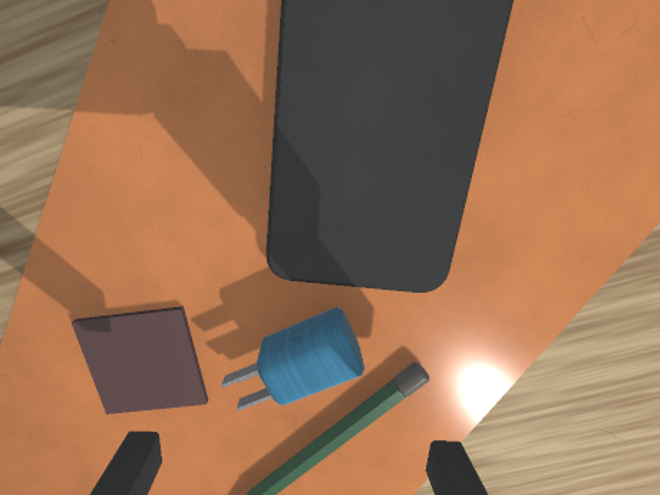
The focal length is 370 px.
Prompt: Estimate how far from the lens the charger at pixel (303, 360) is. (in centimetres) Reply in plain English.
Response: 13.5 centimeters from the camera.

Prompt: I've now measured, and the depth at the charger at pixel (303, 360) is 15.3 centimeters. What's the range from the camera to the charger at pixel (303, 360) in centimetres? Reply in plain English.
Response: The camera is 15.3 centimeters from the charger at pixel (303, 360).

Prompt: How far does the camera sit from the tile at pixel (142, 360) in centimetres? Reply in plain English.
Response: The depth is 18 centimeters.

